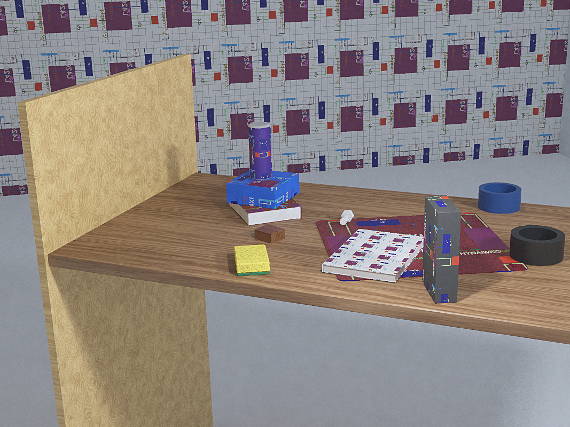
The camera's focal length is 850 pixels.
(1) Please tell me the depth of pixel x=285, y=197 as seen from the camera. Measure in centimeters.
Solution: Roughly 202 centimeters
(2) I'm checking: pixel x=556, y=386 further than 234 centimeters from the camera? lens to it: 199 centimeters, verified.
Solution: Nope
